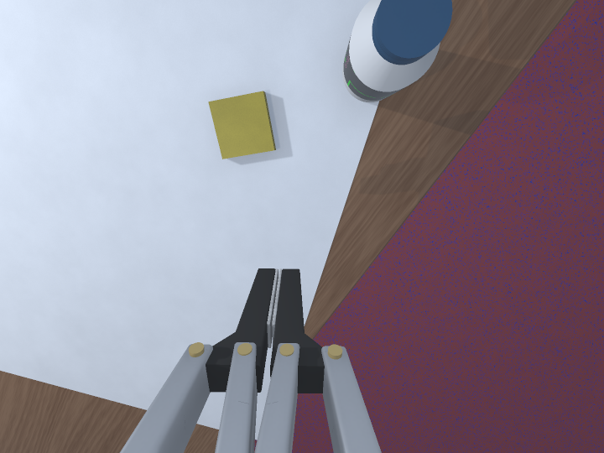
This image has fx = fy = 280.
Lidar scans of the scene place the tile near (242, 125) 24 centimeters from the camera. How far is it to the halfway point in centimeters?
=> 12 centimeters.
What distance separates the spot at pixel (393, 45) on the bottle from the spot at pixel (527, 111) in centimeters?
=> 129 centimeters.
